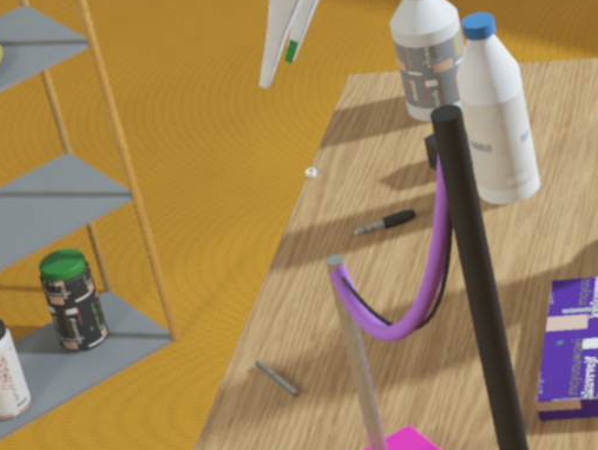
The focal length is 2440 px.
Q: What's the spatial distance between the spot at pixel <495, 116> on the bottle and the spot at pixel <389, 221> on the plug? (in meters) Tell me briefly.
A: Somewhere around 0.15m.
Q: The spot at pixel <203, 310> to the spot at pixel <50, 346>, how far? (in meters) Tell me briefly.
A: About 0.25m apart.
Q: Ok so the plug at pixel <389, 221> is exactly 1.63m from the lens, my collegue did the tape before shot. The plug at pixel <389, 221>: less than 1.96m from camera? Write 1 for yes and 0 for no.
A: 1
